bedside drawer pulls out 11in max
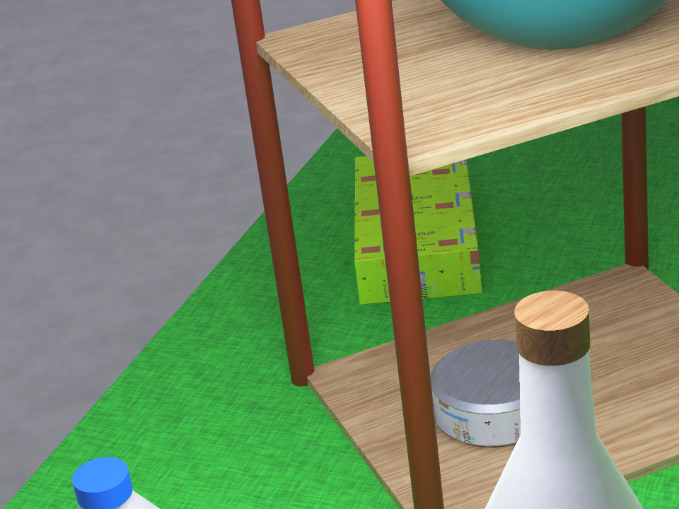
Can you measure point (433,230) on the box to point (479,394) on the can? About 9.1in.
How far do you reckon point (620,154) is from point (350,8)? About 89.1in.
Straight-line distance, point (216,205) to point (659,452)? About 73.8in.
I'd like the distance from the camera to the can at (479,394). About 40.3in.
